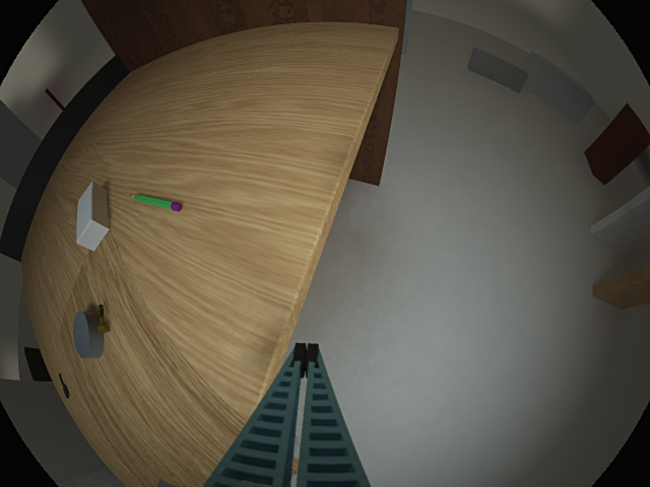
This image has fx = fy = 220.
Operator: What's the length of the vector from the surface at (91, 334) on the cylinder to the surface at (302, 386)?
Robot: That's roughly 0.678 m.
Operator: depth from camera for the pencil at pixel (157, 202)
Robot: Roughly 0.173 m.
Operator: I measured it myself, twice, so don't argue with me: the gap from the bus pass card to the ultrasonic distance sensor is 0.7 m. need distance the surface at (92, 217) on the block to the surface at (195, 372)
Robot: The distance is about 0.212 m.
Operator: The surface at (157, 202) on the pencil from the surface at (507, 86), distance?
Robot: The distance is about 2.352 m.
